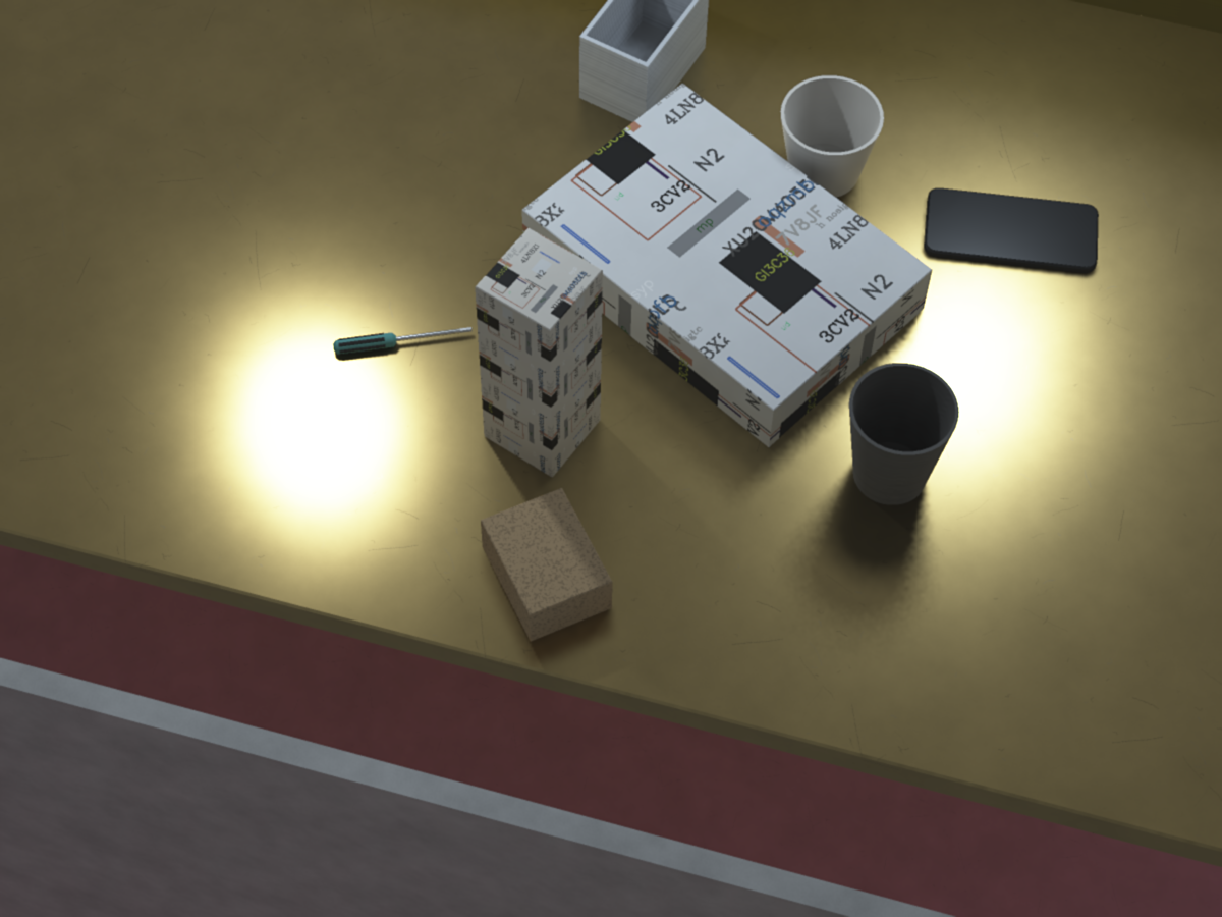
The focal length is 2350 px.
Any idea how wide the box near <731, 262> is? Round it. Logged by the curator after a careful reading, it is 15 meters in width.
15 meters can't be right. It looks like about 0.2 meters.
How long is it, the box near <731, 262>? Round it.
~0.3 meters
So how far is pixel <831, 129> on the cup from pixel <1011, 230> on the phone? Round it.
~0.2 meters
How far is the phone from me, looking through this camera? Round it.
~2.1 meters
